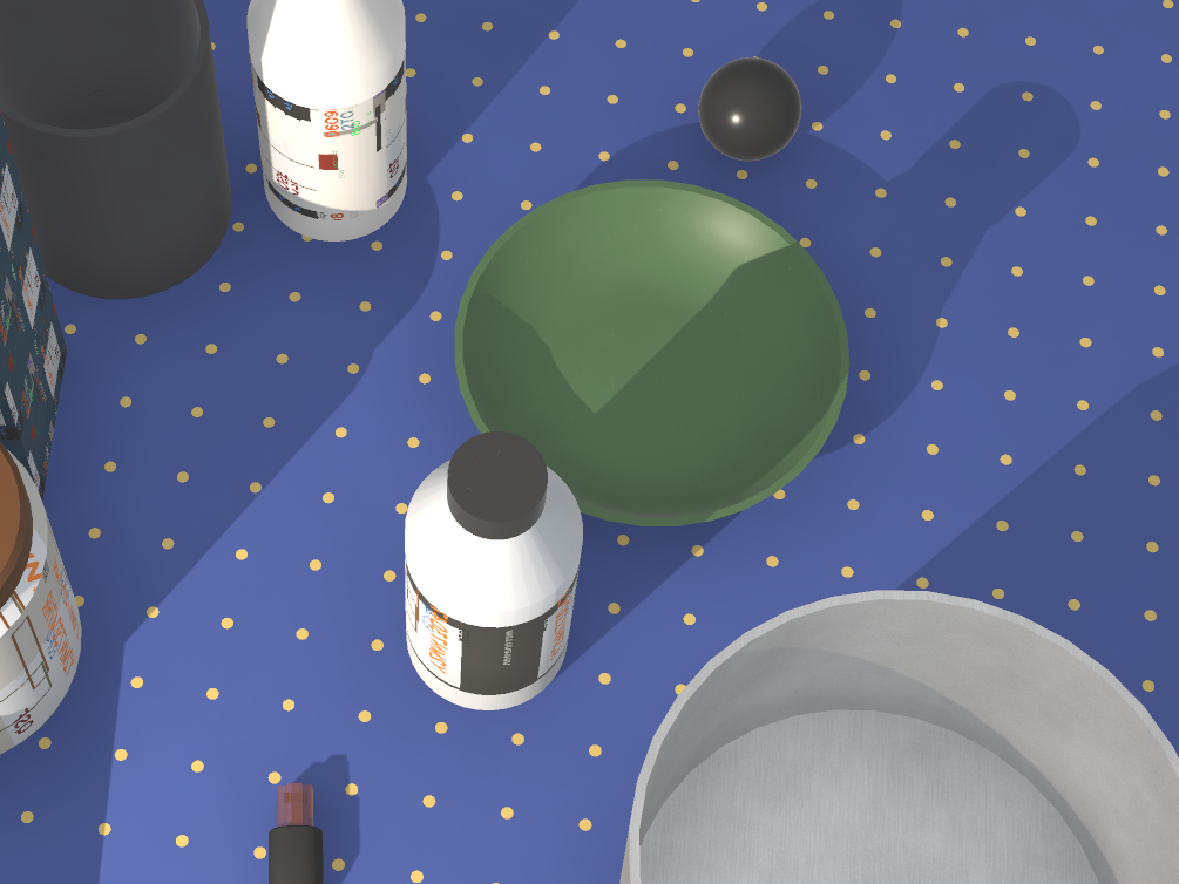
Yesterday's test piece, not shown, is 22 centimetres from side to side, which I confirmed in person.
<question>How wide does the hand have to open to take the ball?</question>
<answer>It measures about 4 centimetres.</answer>
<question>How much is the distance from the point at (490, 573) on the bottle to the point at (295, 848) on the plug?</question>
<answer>My estimate is 12 centimetres.</answer>
